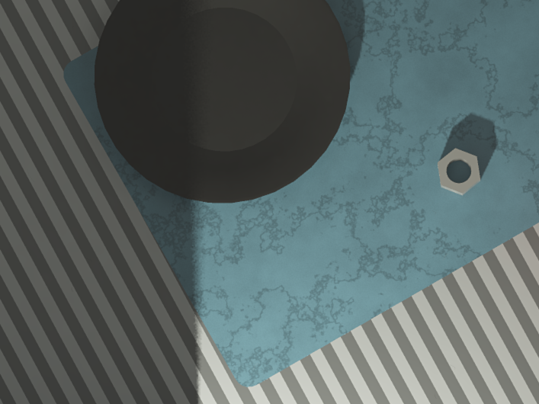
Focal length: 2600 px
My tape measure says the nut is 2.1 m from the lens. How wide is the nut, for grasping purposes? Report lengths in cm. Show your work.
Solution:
Distance ≈ 210.0 cm (as stated)
Edges: (439, 174), (478, 168)
Size in the image = √((478 - 439)² + (174 - 168)²) = 39 px
Physical size = distance · size in the image / focal length = 210.0 · 39 / 2600 = 3.1 cm
